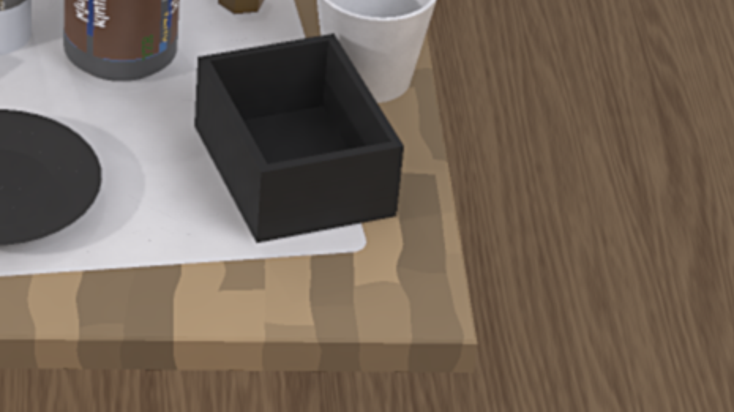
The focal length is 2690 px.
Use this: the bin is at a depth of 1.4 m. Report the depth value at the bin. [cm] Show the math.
Depth = 140.0 cm (your figure)
Answer: 140.0 cm
